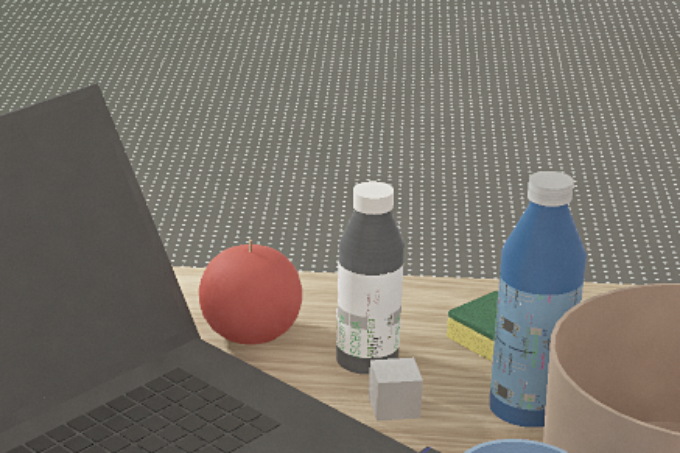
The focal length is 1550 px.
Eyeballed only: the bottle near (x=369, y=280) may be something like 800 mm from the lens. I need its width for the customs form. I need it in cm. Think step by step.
Depth ≈ 116.8 cm
Endpoints: (337, 277), (401, 279)
Size in pixels = √((401 − 337)² + (279 − 277)²) = 64 px
Real size = depth × size in pixels / focal length = 116.8 × 64 / 1550 = 4.8 cm
